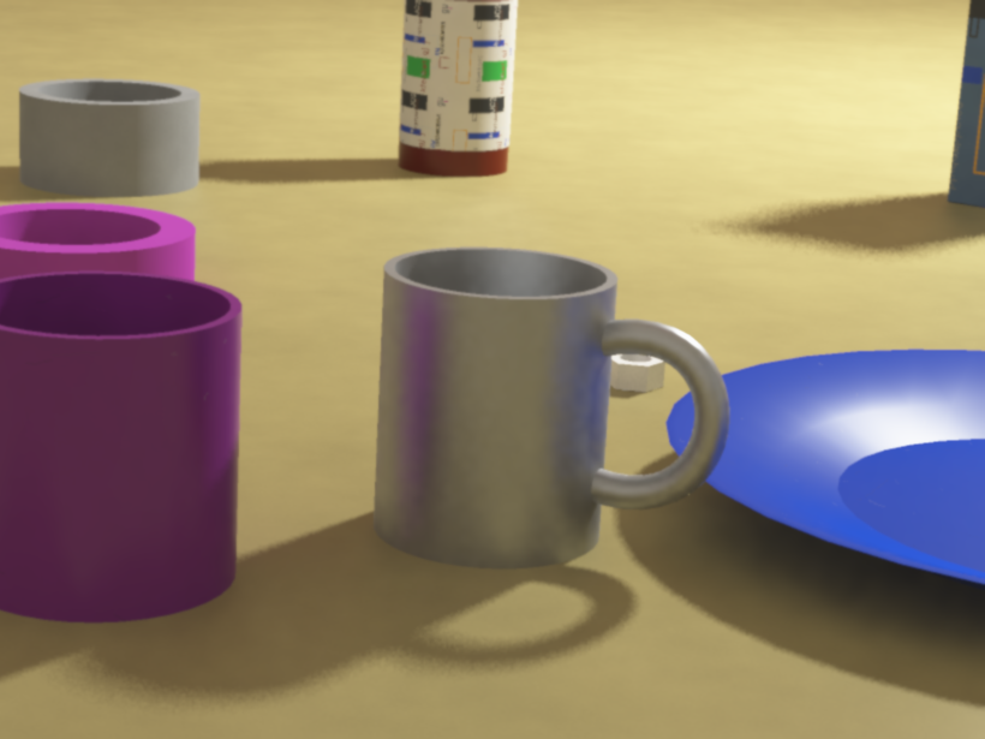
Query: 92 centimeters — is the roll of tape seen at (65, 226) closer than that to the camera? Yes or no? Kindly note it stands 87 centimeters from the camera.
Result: yes
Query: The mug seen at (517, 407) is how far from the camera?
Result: ~54 centimeters
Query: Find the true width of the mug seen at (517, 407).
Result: ~9.1 centimeters
